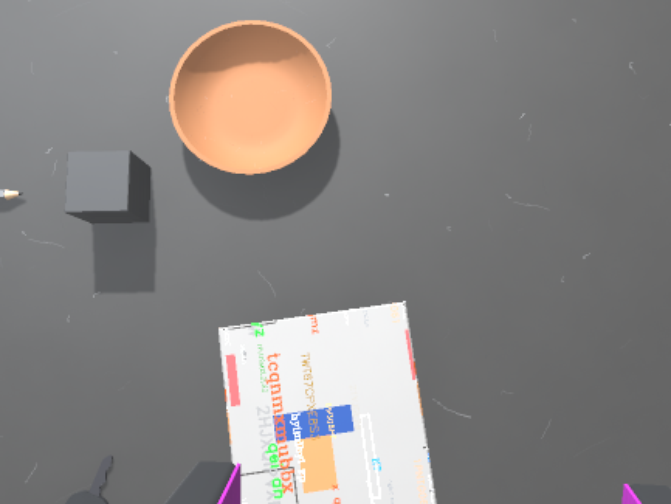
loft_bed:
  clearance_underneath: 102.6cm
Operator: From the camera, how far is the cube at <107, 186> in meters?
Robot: 0.336 meters.
